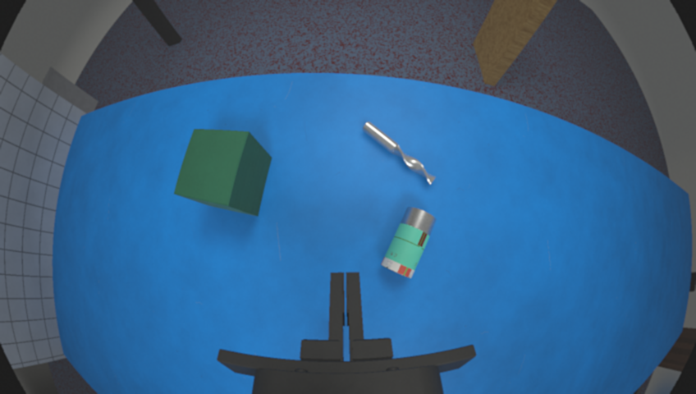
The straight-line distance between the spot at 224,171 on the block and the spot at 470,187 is 206 millimeters.
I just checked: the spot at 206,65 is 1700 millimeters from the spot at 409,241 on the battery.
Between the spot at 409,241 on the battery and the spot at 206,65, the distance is 1700 millimeters.
